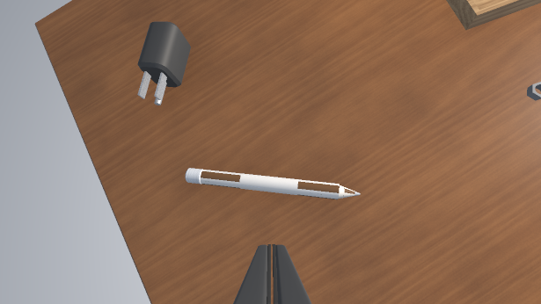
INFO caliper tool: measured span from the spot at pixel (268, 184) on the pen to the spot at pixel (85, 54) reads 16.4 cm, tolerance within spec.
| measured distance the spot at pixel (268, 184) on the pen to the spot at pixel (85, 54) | 16.4 cm. |
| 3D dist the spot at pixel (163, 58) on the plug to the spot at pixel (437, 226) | 16.9 cm. |
